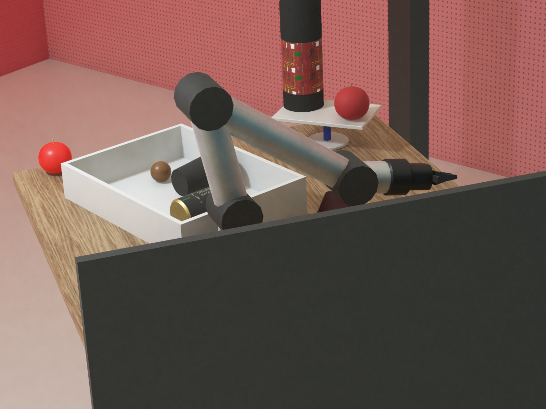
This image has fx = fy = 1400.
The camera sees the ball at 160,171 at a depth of 285 cm.
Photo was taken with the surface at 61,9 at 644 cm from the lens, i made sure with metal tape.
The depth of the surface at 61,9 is 644 cm.
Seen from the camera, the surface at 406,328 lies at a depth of 242 cm.
